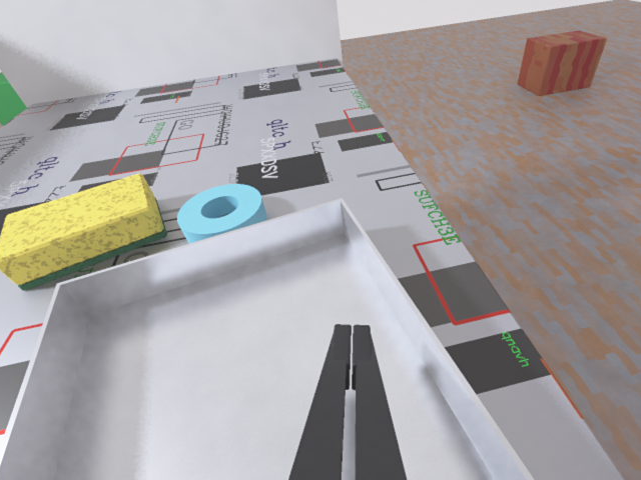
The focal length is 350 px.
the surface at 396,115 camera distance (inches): 92
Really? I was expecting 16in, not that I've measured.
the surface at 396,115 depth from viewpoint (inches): 92
